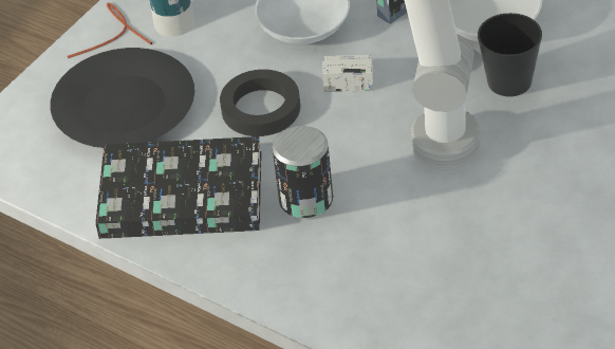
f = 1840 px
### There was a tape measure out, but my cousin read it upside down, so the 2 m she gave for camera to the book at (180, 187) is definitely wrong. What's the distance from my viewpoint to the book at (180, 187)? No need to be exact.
~2.5 m.

